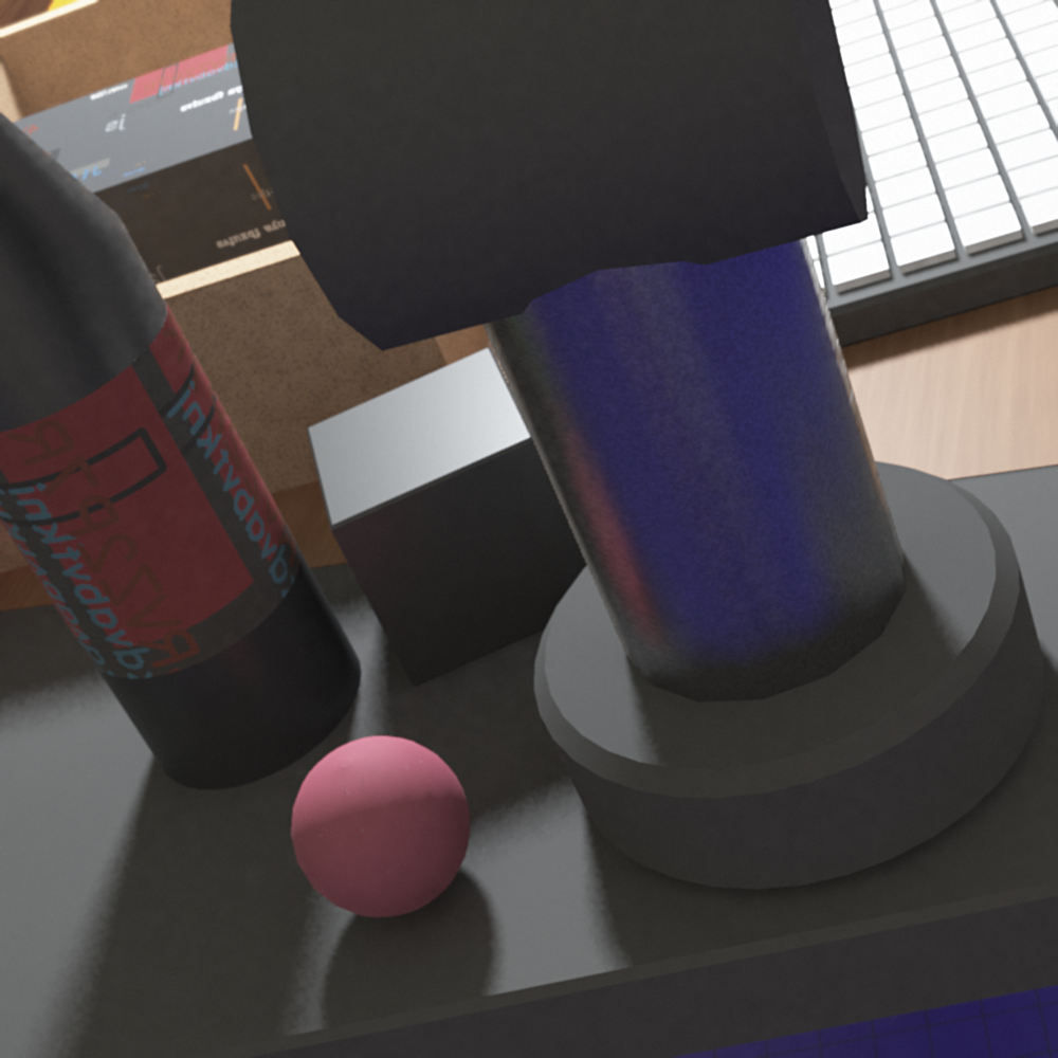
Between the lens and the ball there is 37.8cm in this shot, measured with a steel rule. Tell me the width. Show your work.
Distance from the camera ≈ 37.8 cm (from the question)
Edges: (318, 890), (445, 762)
Size in pixels = √((445 − 318)² + (890 − 762)²) = 180 px
Focal length ≈ 1790 px
Physical size = distance from the camera × size in pixels ÷ focal length = 37.8 × 180 ÷ 1790 = 3.8 cm
